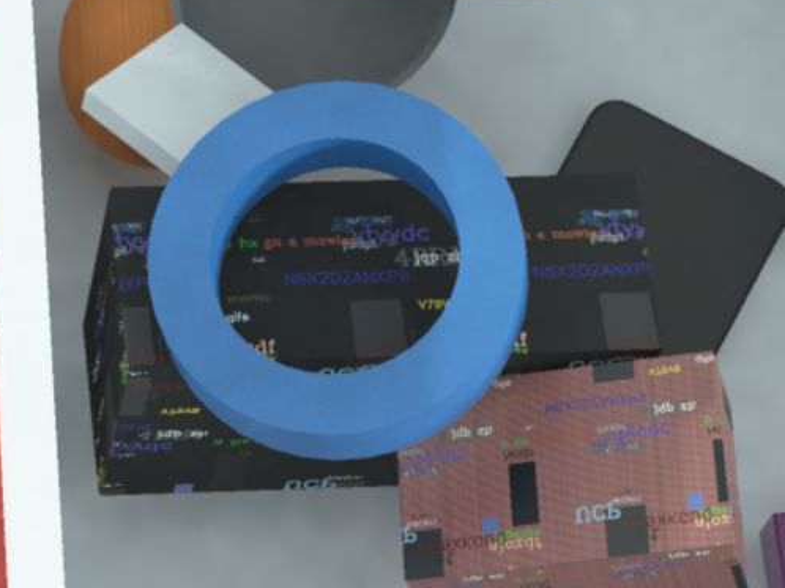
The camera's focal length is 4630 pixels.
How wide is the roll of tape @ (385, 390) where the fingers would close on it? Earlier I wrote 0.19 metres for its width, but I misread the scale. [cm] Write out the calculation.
Depth ~ 139.5 cm
Edges: (155, 313), (520, 227)
Size in pixels = sqrt((520 - 155)**2 + (313 - 227)**2) = 375 px
Real size = depth * size in pixels / focal length = 139.5 * 375 / 4630 = 11.3 cm
